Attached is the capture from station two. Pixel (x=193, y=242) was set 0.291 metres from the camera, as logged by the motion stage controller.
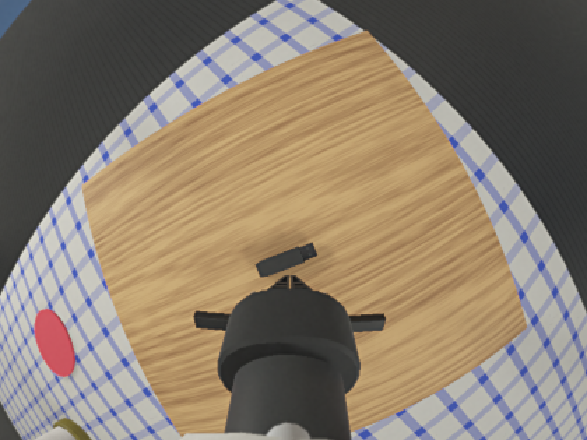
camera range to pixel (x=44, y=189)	1.28 metres
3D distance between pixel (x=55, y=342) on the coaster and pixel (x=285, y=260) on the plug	0.405 metres
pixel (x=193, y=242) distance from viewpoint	0.291 metres
